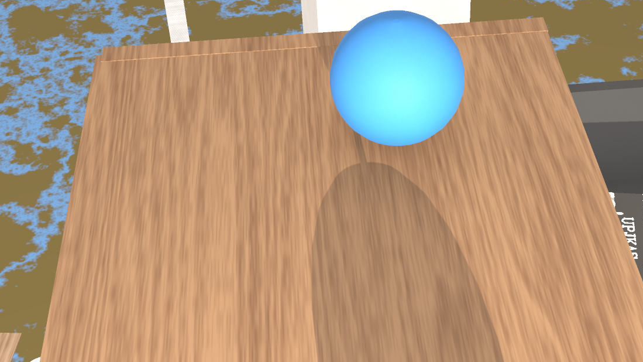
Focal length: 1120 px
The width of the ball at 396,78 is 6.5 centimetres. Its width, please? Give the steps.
Physical size = 6.5 cm (your figure)
Answer: 6.5 cm
